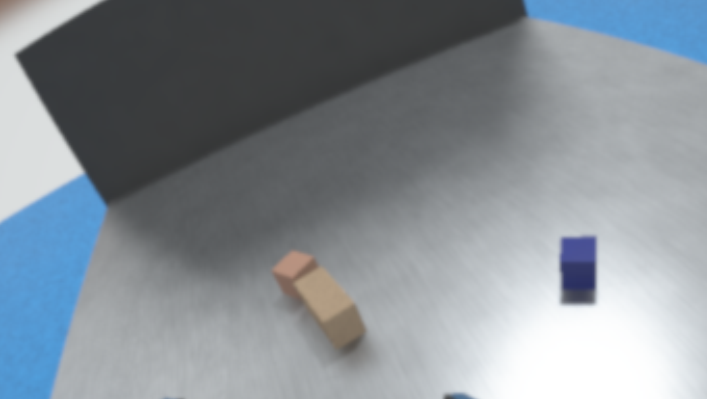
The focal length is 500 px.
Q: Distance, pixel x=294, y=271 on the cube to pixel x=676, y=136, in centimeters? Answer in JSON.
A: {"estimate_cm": 43.3}
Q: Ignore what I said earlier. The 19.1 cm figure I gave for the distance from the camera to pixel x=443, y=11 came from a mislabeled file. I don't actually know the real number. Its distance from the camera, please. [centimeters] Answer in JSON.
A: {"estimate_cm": 92.4}
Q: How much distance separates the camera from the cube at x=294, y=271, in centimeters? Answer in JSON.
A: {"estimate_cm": 44.1}
